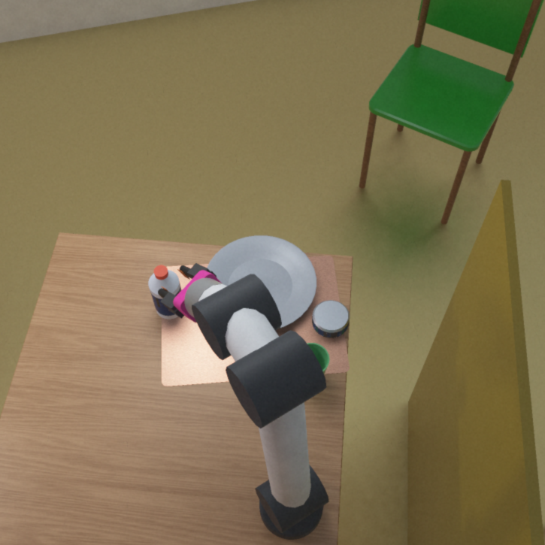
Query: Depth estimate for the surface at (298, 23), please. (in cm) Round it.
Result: 356 centimeters
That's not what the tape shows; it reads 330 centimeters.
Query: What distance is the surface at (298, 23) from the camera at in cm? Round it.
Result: 330 centimeters
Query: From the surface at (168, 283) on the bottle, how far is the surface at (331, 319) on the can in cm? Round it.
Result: 34 centimeters
